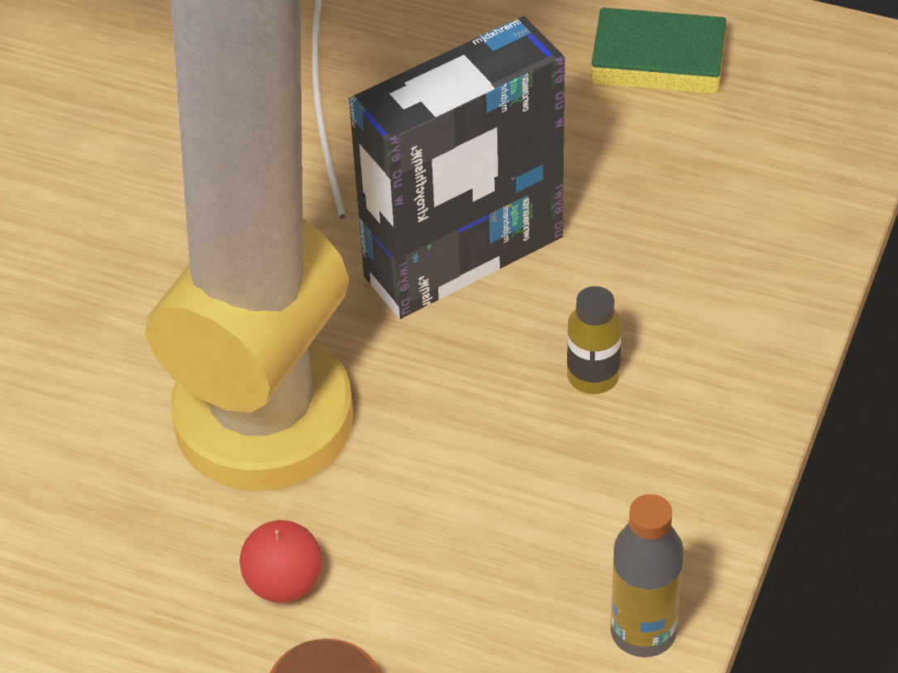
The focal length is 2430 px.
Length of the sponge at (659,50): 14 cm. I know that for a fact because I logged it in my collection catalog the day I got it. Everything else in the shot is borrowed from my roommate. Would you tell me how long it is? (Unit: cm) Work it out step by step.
Actual size ≈ 14.0 cm (given)
No estimate is needed, so the answer is 14.0 cm.
